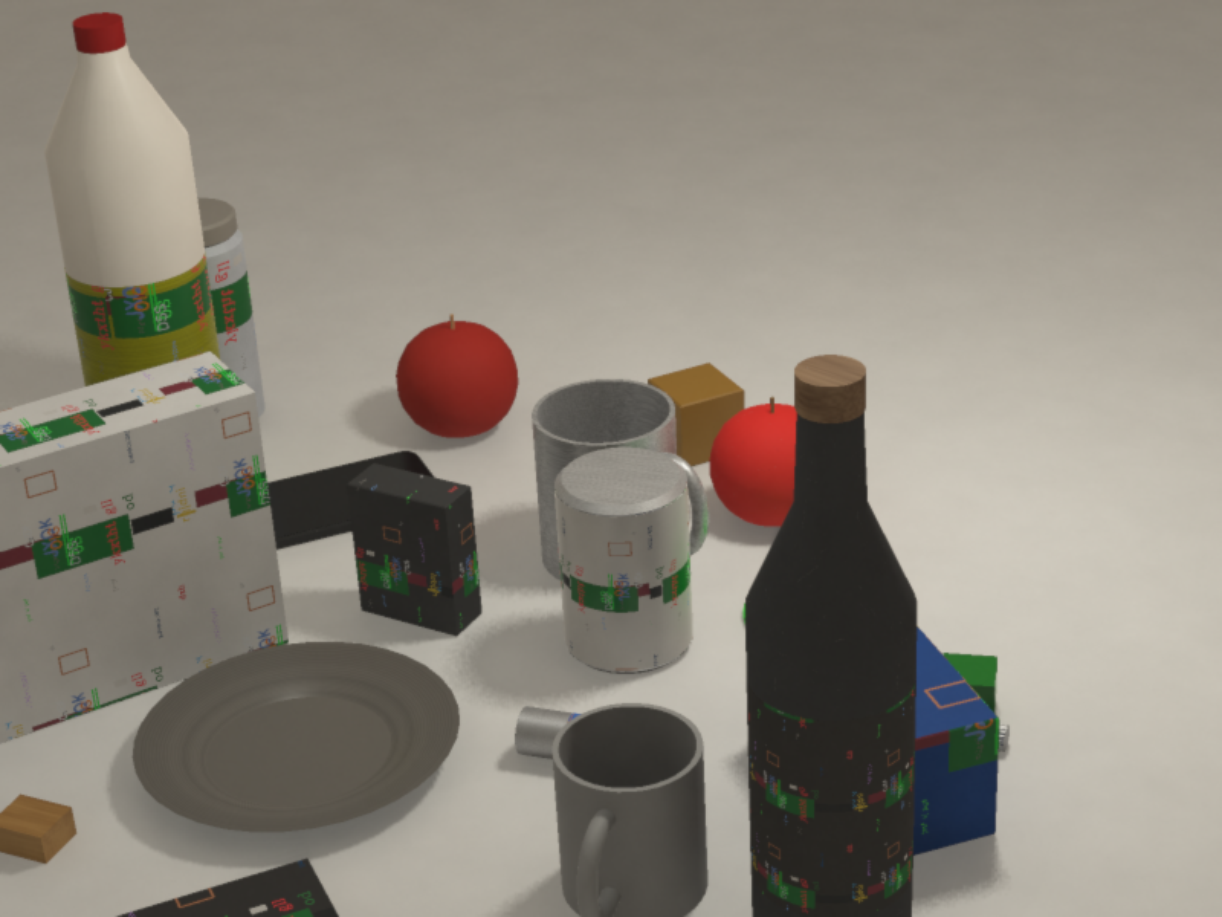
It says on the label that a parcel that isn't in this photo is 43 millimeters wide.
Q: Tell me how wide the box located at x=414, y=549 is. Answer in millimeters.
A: 75 millimeters
